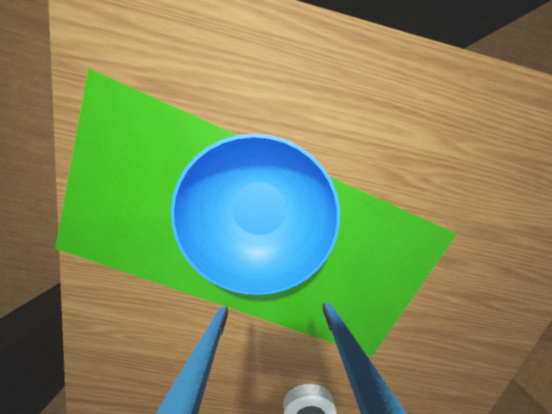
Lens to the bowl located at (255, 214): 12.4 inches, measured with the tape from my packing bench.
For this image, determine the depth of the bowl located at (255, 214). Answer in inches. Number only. 12.4
